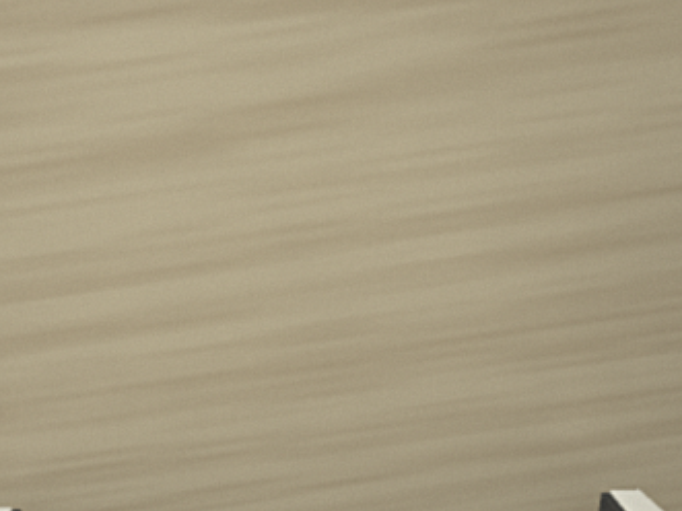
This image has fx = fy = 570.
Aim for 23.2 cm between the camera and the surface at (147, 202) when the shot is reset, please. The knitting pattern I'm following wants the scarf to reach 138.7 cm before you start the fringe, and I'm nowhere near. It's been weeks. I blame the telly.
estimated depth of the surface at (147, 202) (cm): 7.9
